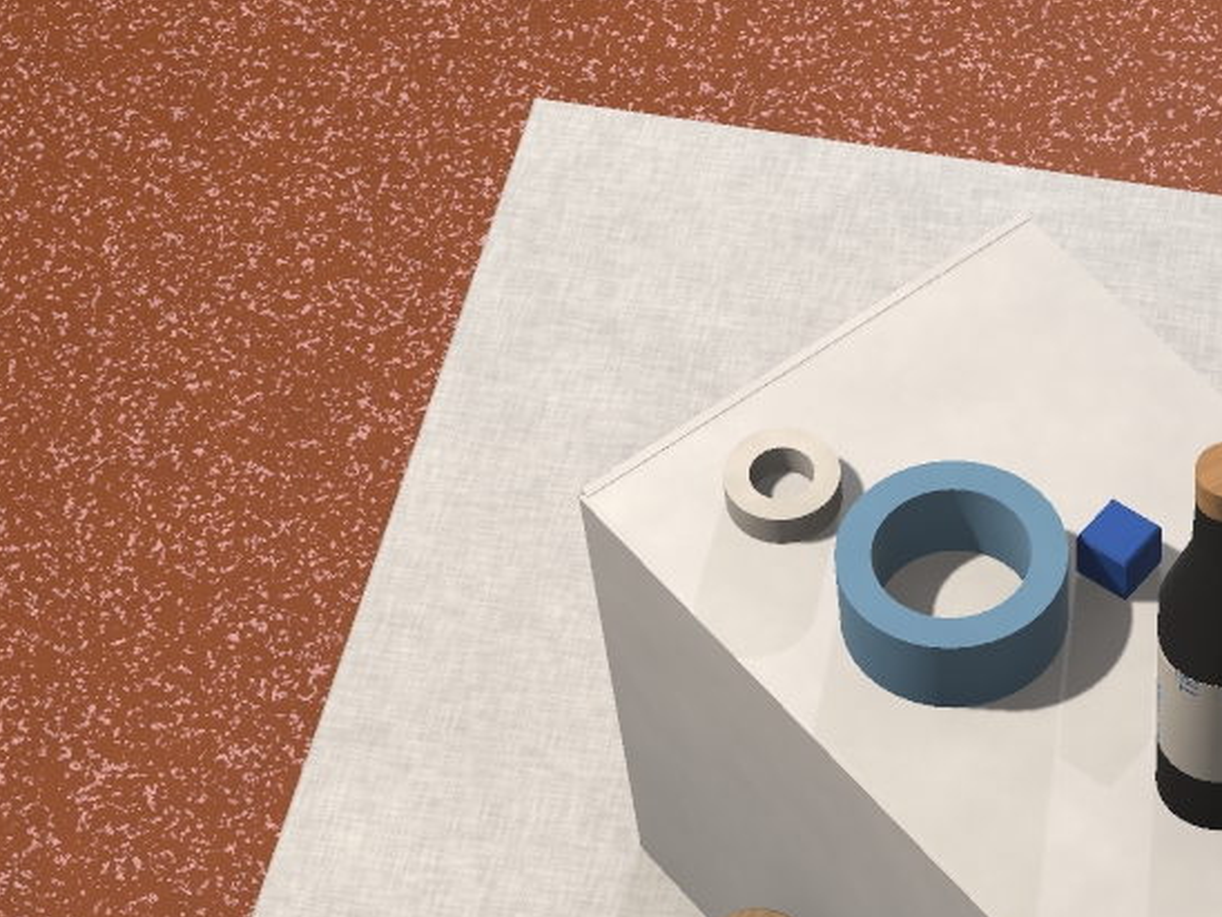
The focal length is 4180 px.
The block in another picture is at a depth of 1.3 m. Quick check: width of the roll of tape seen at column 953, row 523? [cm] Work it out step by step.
Depth ≈ 196.0 cm
Endpoints: (838, 588), (1067, 578)
Size in pixels = √((1067 - 838)² + (588 - 578)²) = 229 px
Real size = depth × size in pixels / focal length = 196.0 × 229 / 4180 = 10.7 cm
